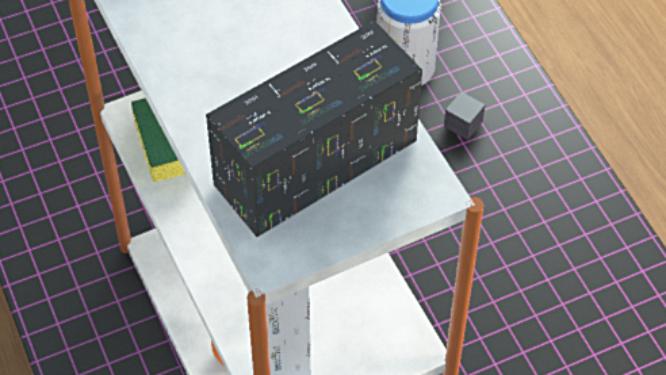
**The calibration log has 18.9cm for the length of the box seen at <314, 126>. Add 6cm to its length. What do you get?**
24.9cm

